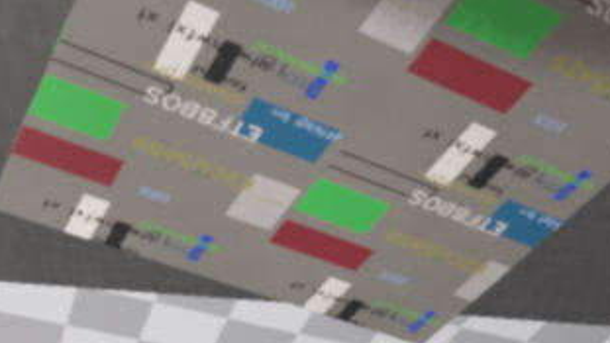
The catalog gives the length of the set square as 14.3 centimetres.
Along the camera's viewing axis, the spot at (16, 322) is 38.7 centimetres out.
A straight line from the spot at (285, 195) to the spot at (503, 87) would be 7.7 centimetres long.
